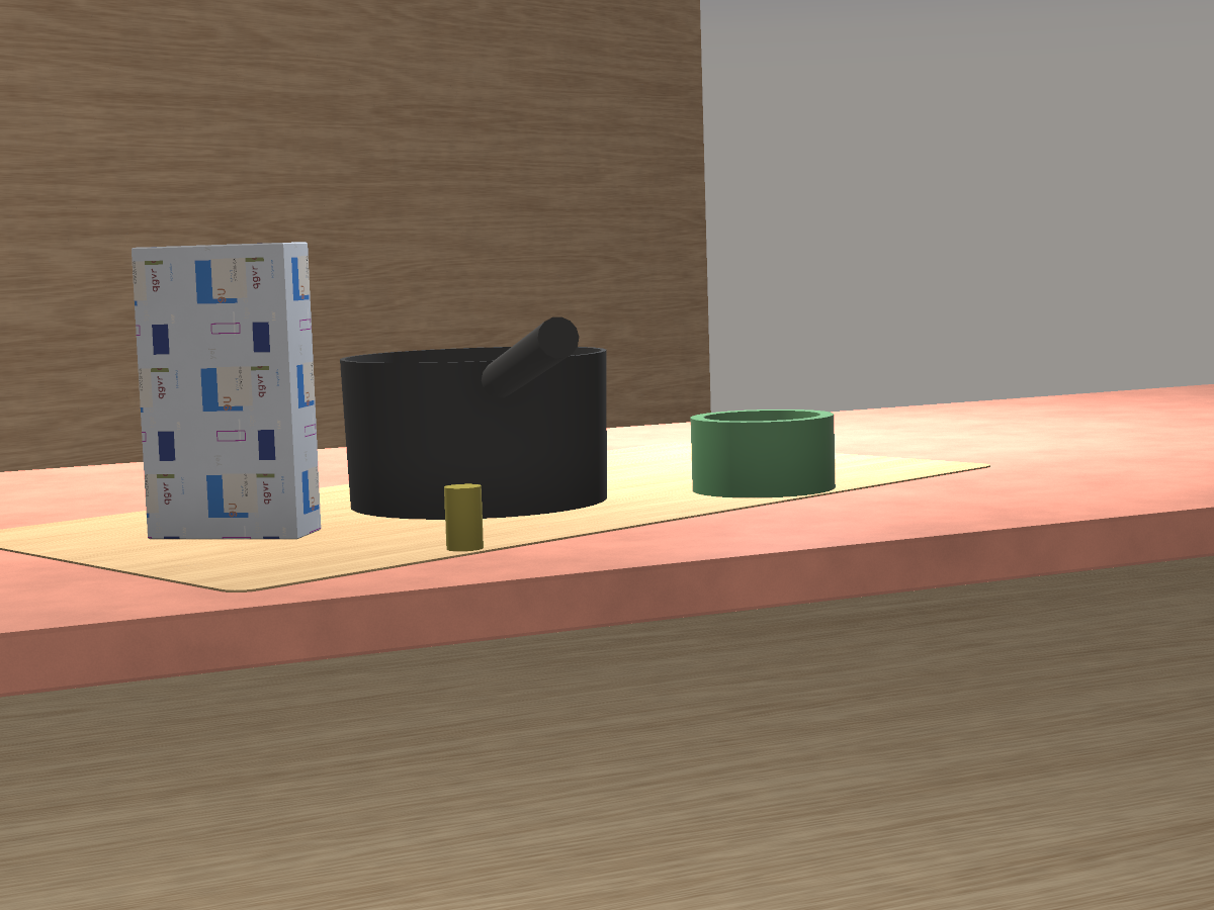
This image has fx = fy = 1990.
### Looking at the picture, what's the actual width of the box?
100 mm

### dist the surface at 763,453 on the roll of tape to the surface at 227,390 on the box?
338 mm

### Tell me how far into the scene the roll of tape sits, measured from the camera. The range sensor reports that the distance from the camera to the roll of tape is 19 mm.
19 mm can't be right. It looks like about 1253 mm.

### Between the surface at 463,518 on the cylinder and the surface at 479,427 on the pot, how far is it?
133 mm

